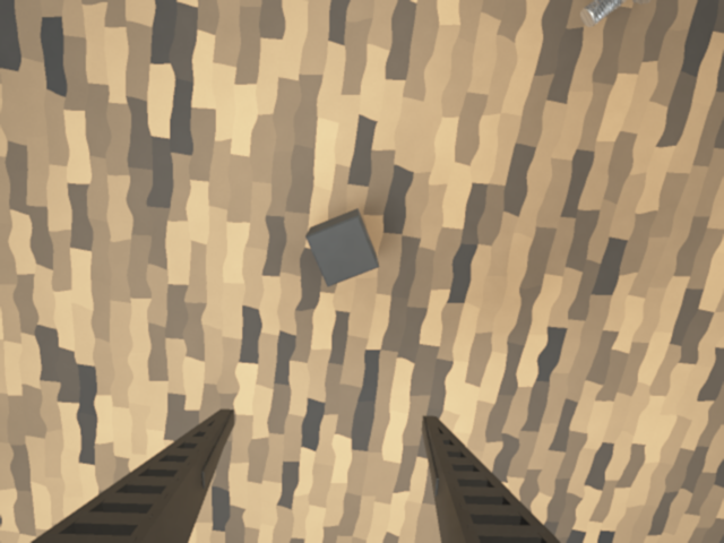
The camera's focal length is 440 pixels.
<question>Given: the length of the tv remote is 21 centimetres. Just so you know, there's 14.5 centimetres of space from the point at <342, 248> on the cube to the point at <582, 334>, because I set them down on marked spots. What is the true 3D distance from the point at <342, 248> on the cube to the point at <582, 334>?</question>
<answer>14.5 centimetres</answer>
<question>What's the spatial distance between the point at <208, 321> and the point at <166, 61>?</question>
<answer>12.9 centimetres</answer>
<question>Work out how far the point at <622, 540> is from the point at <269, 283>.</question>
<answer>27.8 centimetres</answer>
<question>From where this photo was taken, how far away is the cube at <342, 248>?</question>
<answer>20.1 centimetres</answer>
